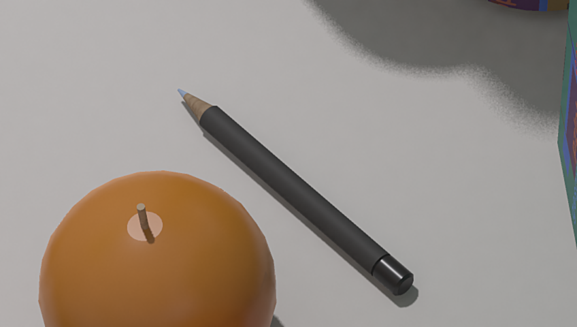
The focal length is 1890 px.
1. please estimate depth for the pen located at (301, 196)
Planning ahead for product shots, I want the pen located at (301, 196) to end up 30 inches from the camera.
25.8 inches
